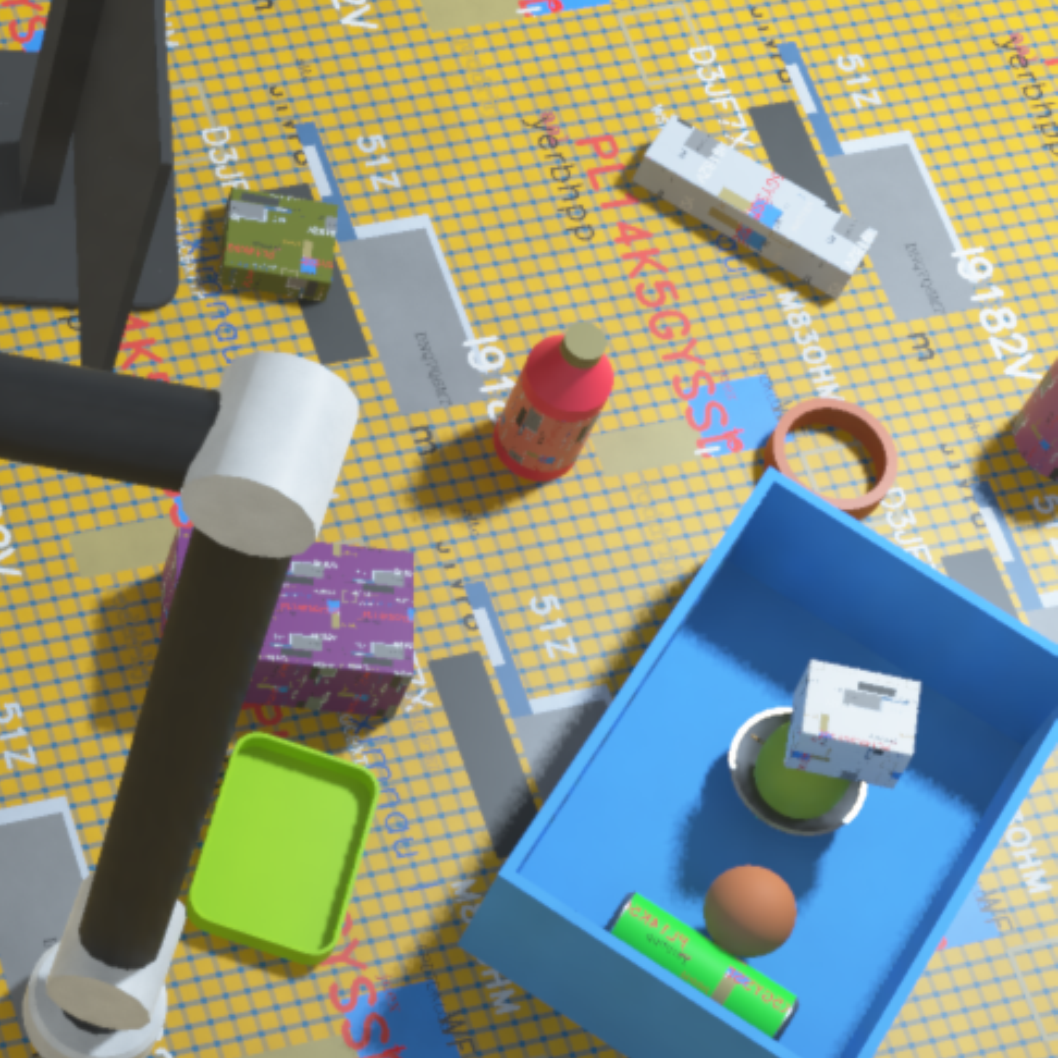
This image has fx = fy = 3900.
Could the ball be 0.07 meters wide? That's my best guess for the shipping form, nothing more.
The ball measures 0.06 meters across.
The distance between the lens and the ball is 2.57 meters.
